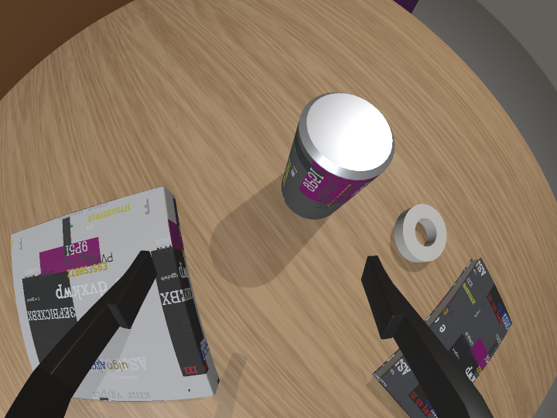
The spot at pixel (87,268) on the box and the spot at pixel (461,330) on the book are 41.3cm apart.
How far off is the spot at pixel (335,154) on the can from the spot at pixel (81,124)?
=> 34.2cm.
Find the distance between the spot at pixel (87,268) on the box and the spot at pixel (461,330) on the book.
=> 41.3cm.
